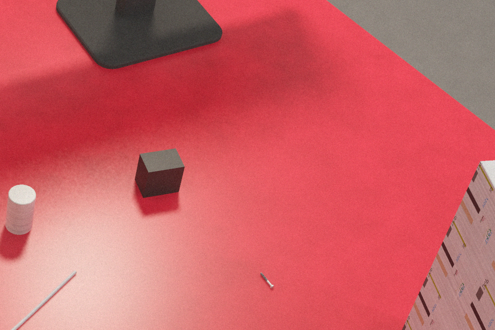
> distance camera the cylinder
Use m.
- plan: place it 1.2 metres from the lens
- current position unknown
1.52 metres
